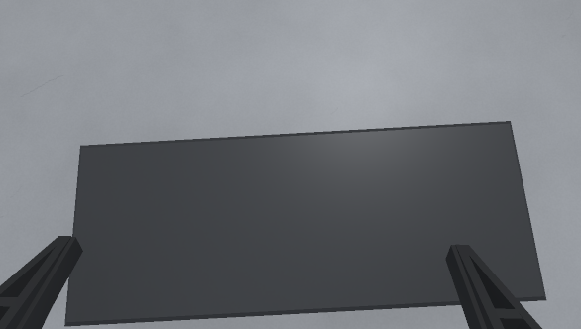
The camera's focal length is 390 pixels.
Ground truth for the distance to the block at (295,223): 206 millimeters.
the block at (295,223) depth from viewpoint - 206 millimeters
